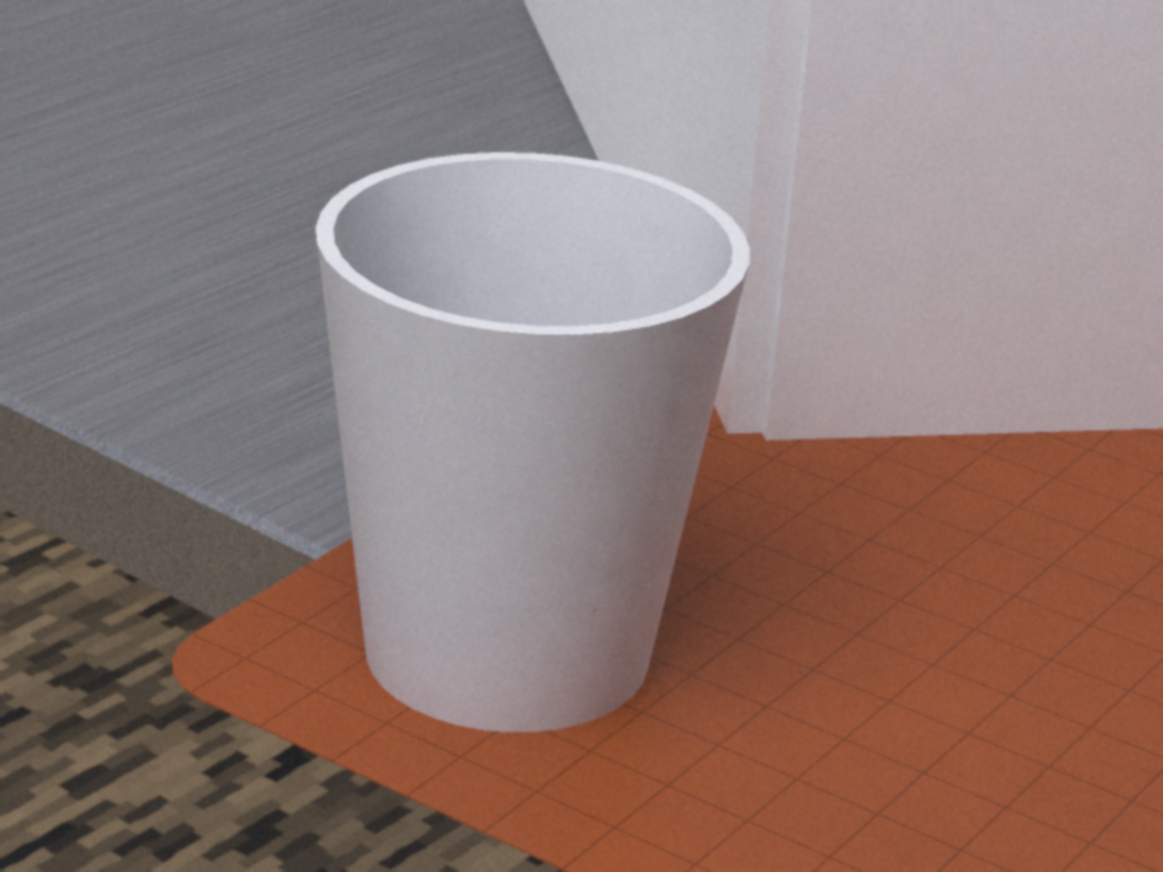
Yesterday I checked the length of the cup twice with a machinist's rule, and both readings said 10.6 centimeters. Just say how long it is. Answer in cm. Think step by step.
True span ≈ 10.6 cm, as given
Answer: 10.6 cm
